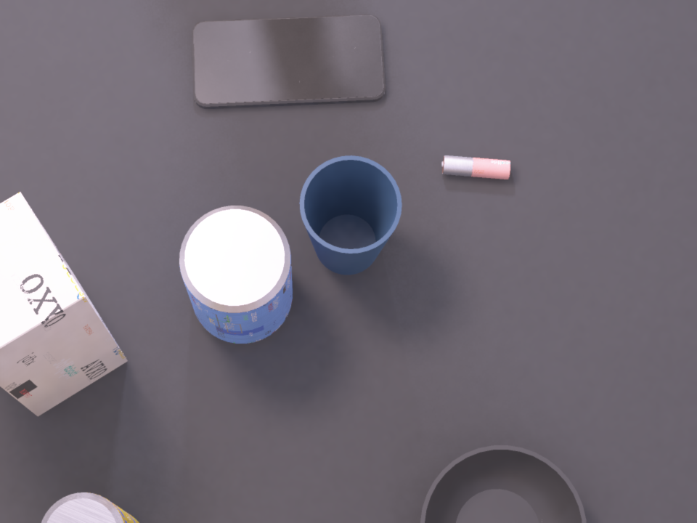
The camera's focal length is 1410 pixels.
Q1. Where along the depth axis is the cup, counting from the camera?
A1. around 41.3in

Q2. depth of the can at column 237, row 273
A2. around 36.6in

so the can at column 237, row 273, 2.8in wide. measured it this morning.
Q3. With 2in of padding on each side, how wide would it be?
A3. 6.8in

